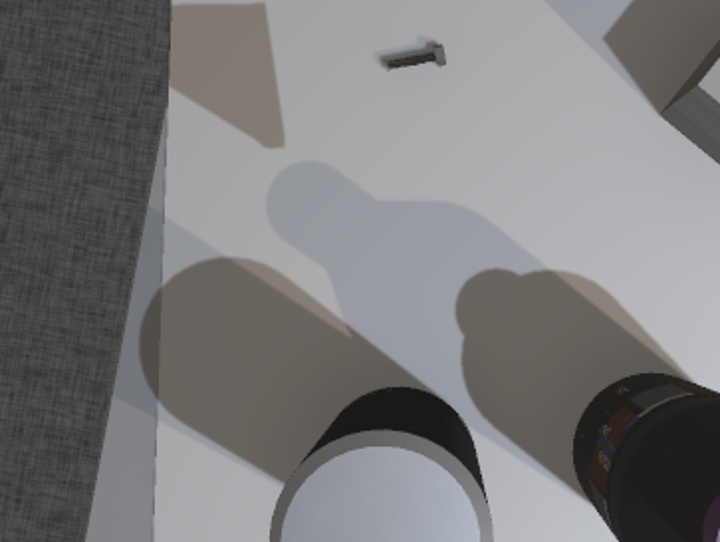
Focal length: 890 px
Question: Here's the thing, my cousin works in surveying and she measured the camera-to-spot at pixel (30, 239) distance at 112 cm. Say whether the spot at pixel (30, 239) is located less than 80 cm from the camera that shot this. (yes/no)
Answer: No

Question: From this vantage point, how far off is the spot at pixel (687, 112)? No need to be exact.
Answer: Depth: 30 cm.

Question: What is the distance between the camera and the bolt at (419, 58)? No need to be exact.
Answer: 33 cm.

